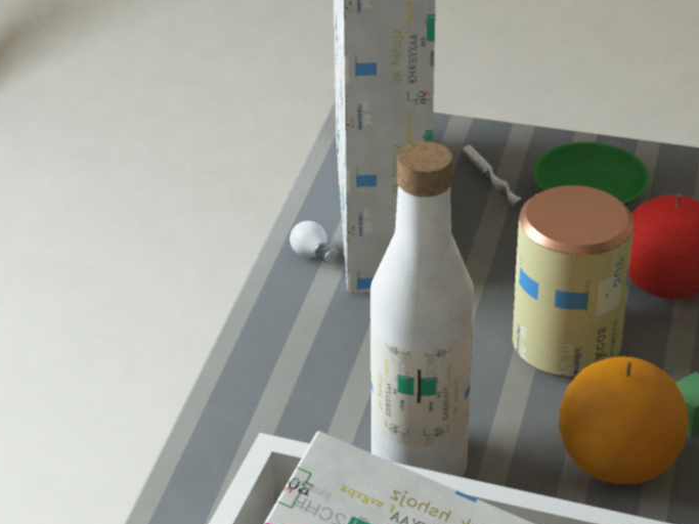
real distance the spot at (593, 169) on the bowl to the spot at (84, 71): 1482 millimeters
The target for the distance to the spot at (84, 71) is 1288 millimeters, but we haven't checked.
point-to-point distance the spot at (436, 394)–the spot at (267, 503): 117 millimeters
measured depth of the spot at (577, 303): 1149 millimeters
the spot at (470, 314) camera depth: 1044 millimeters
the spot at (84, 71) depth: 2723 millimeters
